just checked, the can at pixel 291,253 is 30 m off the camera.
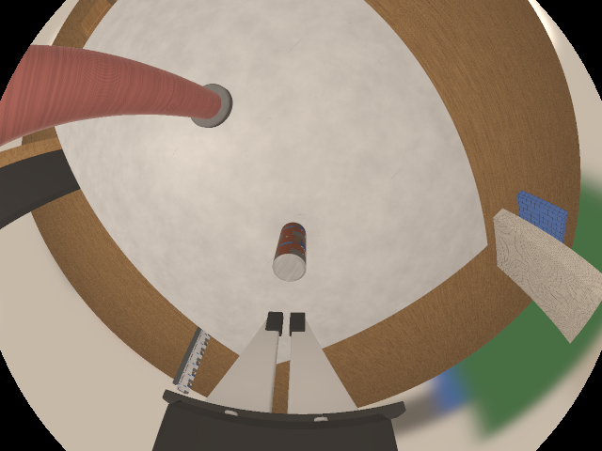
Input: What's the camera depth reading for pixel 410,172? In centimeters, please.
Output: Roughly 37.2 centimeters.
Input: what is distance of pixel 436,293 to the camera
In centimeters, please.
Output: Roughly 163.9 centimeters.
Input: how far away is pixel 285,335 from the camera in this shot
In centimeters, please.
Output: Roughly 57 centimeters.
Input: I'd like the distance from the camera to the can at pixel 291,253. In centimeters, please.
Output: Roughly 30.2 centimeters. The 30 m figure must have the wrong number or unit.
